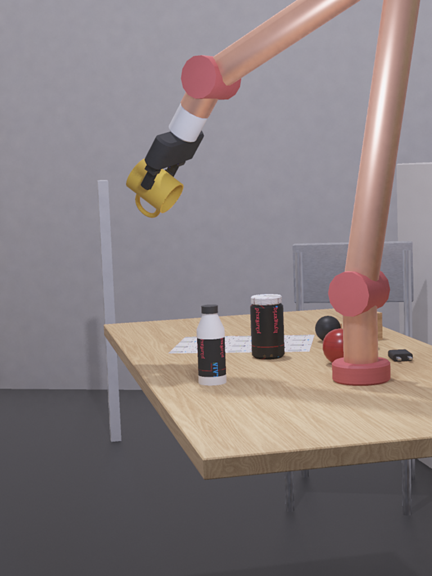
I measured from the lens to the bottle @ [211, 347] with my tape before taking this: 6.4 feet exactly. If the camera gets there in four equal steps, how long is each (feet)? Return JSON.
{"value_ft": 1.6}
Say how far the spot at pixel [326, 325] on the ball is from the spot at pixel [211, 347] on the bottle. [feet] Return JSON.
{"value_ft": 1.6}
